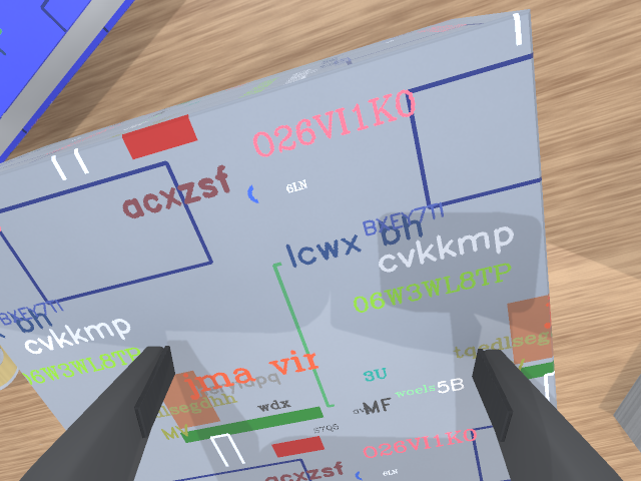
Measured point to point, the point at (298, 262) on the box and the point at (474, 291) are 49 mm apart.
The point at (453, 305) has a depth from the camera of 120 mm.
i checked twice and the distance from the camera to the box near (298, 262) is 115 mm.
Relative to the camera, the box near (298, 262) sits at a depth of 115 mm.
